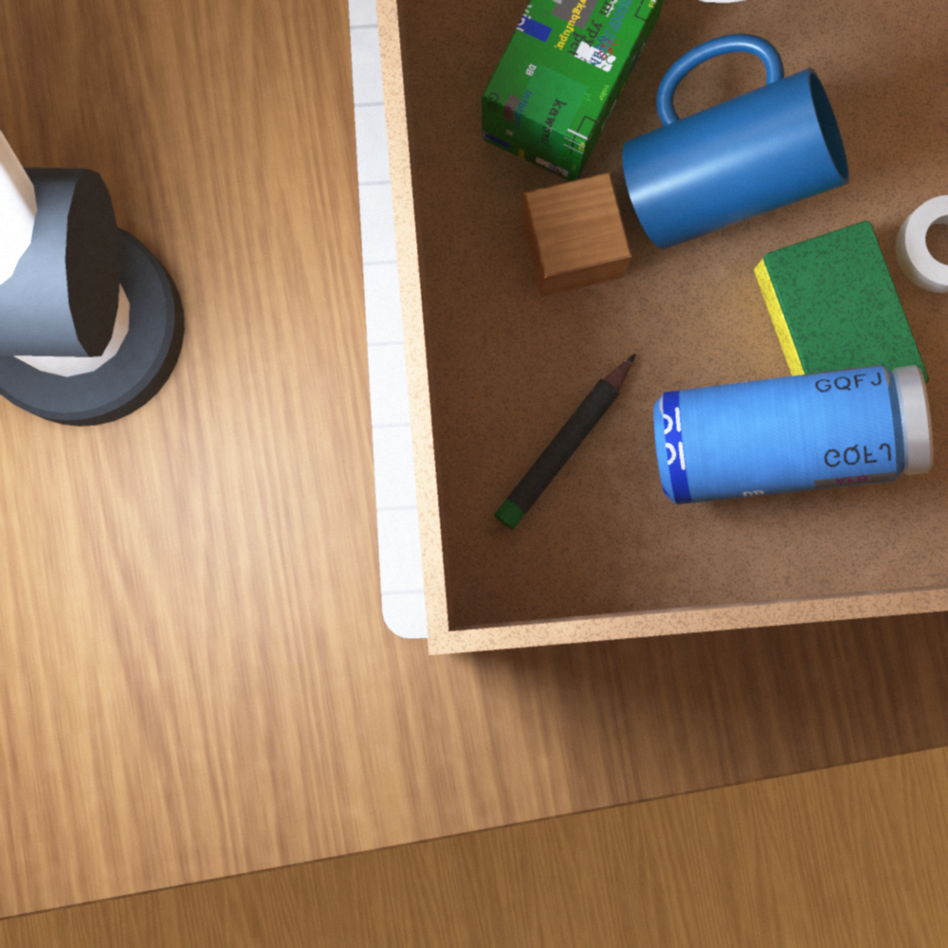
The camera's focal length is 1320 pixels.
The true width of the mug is 12.5 centimeters.
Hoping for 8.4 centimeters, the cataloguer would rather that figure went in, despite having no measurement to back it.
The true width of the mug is 12.5 centimeters.
